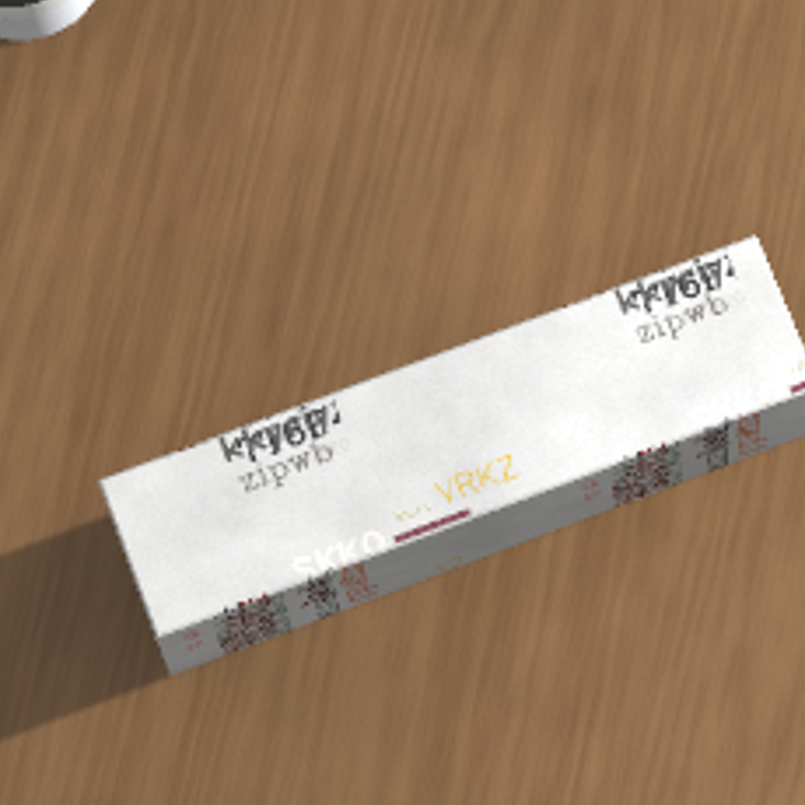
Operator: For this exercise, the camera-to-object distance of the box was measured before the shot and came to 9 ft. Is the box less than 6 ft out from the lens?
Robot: no
